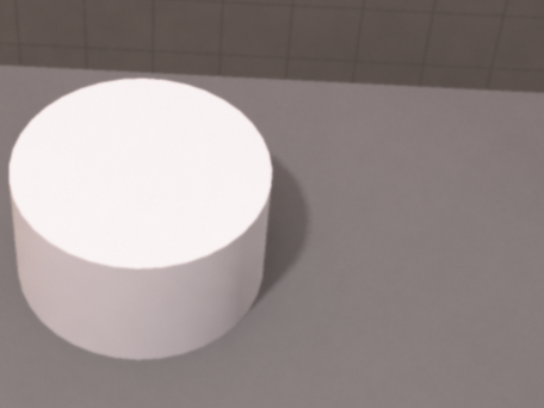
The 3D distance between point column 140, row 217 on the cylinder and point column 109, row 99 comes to 2.5 cm.
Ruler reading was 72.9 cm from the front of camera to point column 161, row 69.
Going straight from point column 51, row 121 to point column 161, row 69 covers 51.2 cm.
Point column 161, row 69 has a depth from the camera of 72.9 cm.
